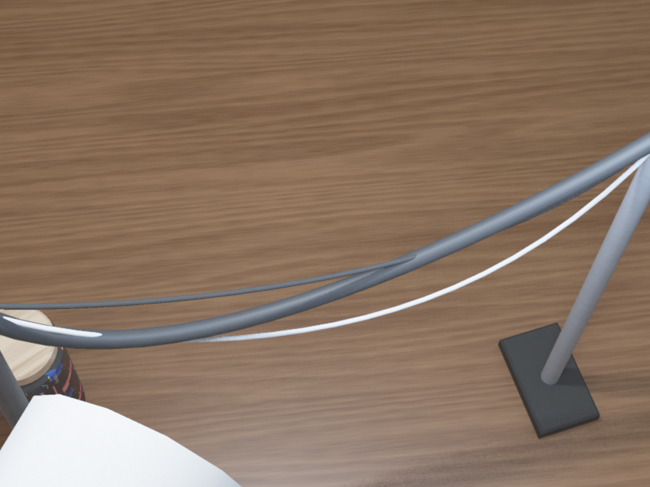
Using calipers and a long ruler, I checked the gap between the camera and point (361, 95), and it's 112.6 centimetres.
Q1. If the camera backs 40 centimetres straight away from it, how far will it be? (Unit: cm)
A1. 152.6 centimetres

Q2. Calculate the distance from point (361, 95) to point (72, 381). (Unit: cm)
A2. approximately 38.7 centimetres

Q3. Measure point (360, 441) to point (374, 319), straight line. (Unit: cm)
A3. approximately 10.7 centimetres

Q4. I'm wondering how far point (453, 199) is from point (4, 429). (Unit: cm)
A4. approximately 42.5 centimetres

